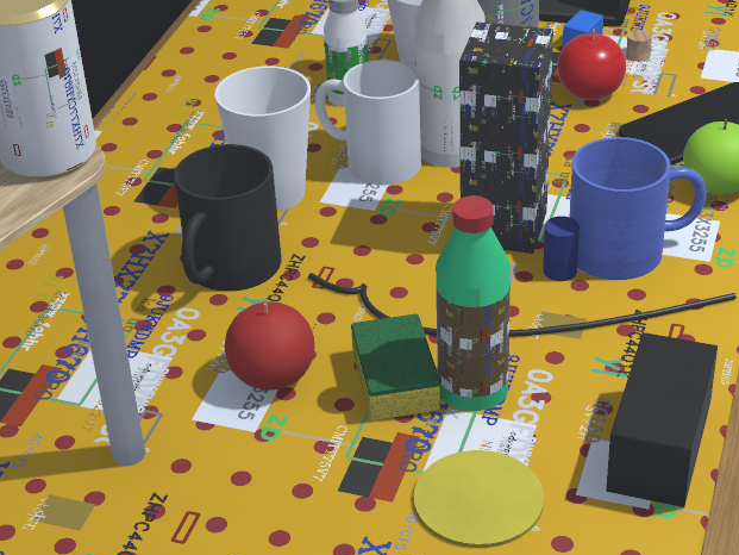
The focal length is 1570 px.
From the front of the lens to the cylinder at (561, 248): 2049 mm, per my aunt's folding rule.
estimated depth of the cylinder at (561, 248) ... 2049 mm
